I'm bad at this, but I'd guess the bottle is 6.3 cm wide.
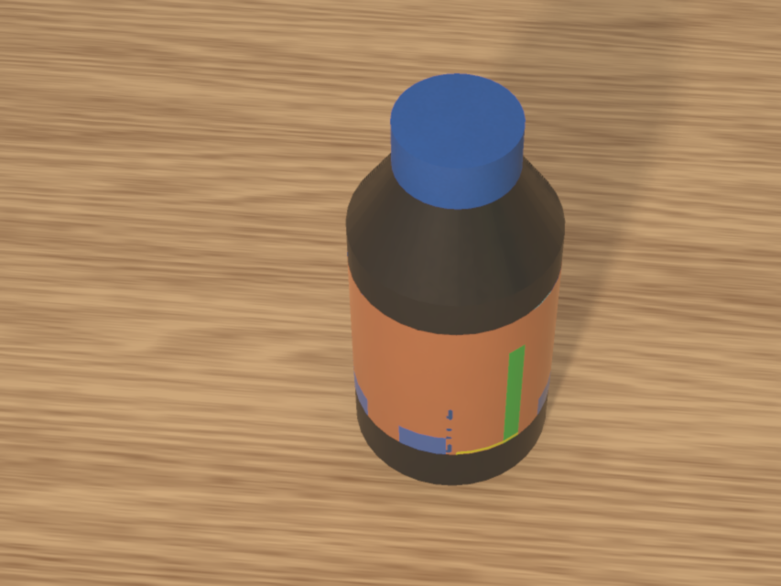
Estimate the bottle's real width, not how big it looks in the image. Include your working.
Depth ≈ 37.4 cm
Opposite edges: (349, 284), (560, 274)
Apparent span = √((560 − 349)² + (284 − 274)²) = 211 px
Focal length ≈ 1570 px
Physical span = depth × apparent span / focal length = 37.4 × 211 / 1570 = 5.0 cm
